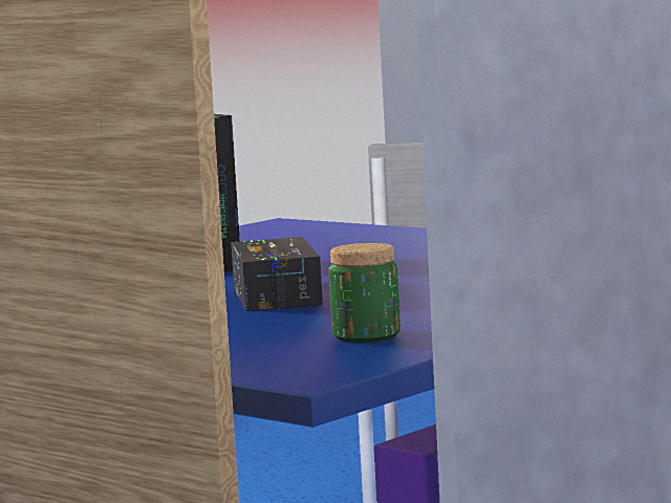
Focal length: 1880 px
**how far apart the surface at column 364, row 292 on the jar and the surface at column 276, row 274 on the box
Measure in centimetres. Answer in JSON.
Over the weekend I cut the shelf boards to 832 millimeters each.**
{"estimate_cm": 25}

